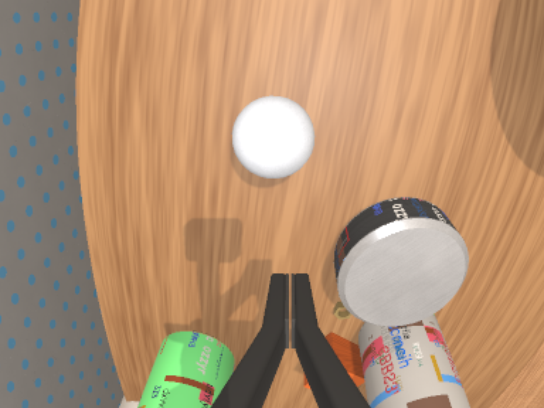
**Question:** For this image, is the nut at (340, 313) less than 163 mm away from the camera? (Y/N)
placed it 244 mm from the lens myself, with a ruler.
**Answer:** N

